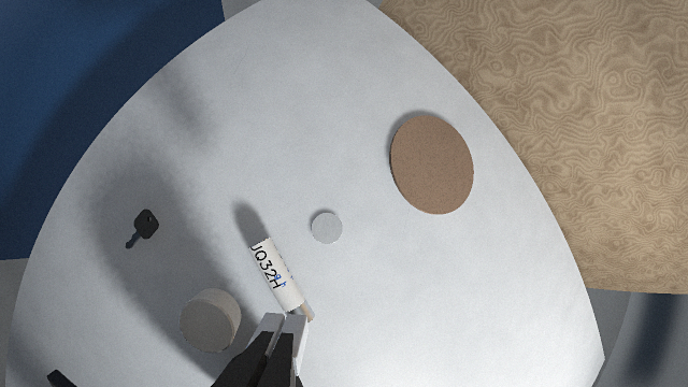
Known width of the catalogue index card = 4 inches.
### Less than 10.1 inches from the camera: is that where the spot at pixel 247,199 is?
yes

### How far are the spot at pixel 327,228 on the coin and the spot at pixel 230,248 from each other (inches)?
2.9 inches

